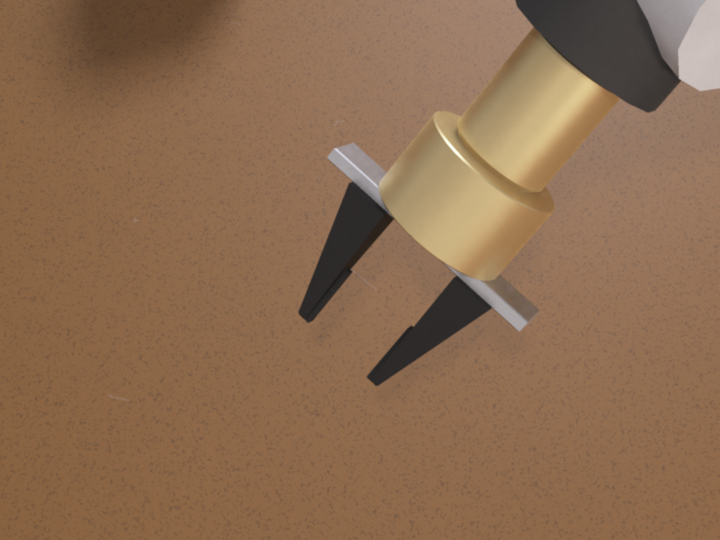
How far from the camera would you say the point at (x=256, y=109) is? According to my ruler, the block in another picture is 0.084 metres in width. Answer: 0.889 metres
